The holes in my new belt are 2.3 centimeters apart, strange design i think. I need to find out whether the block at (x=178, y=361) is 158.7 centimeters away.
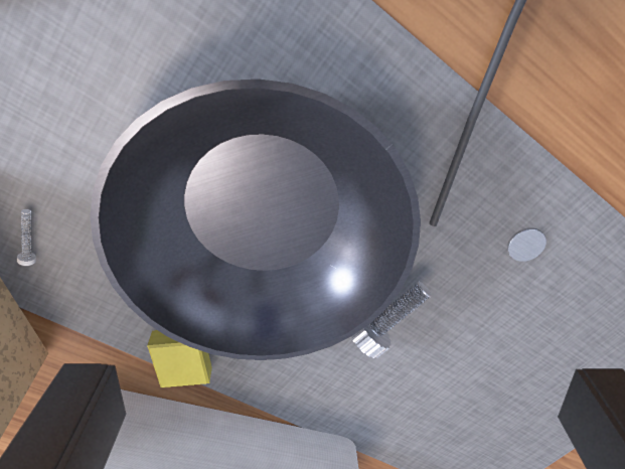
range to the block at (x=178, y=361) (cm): 25.7
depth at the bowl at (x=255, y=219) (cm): 22.6
